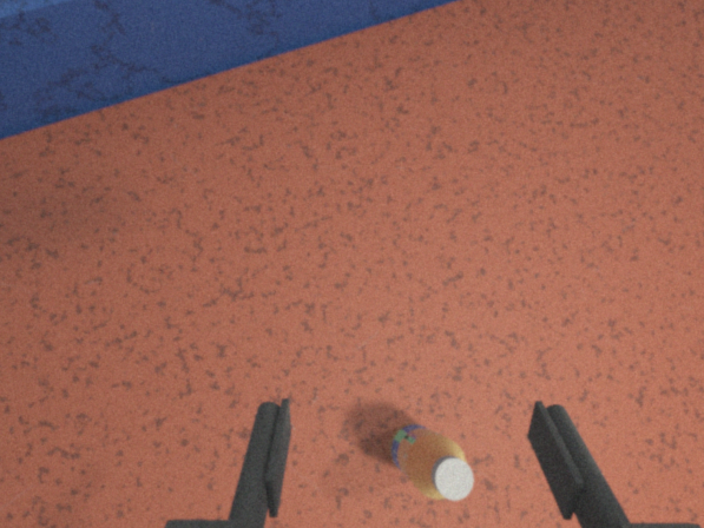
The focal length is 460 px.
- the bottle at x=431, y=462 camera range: 381 mm
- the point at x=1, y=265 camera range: 508 mm
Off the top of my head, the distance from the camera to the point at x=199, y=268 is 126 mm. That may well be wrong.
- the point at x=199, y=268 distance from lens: 527 mm
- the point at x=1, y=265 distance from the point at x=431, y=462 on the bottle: 490 mm
